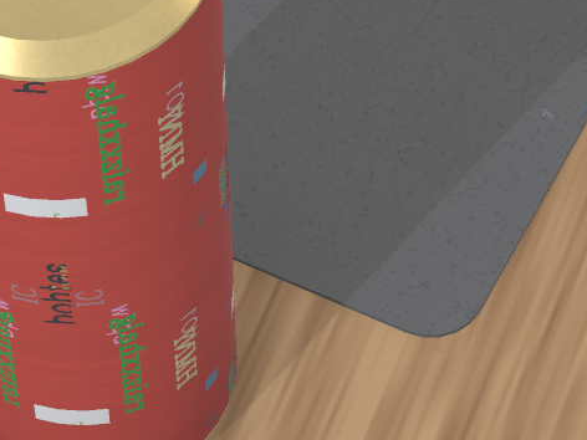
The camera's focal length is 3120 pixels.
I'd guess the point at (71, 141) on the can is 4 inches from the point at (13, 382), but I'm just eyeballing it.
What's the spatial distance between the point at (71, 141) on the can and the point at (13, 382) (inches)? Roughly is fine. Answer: 3 inches
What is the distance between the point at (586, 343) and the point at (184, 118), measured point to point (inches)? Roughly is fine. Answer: 5 inches
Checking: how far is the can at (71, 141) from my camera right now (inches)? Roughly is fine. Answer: 19 inches
